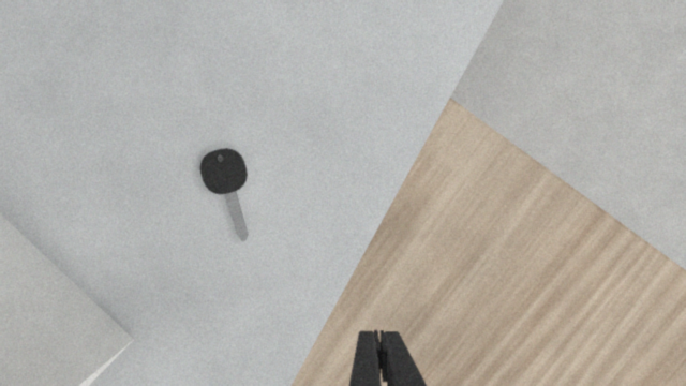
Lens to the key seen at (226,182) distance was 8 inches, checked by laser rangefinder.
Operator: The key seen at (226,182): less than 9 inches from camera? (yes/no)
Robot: Yes.
